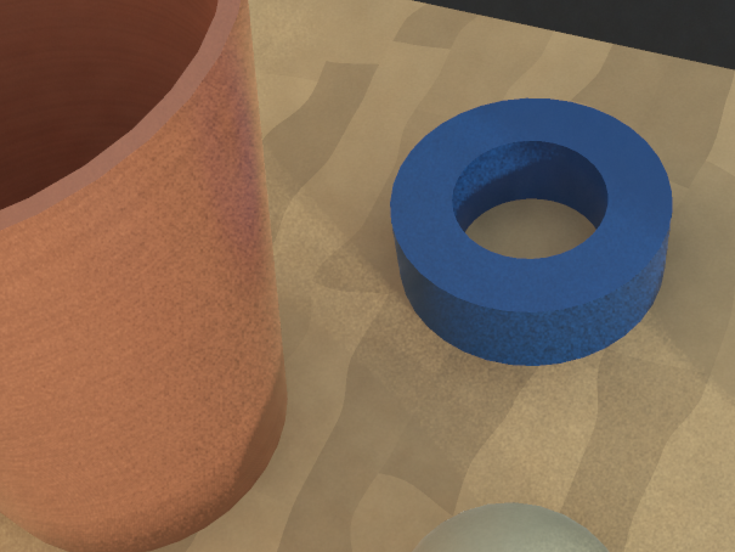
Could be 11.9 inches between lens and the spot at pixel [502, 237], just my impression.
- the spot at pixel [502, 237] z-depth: 10.1 inches
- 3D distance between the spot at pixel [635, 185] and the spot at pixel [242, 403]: 3.7 inches
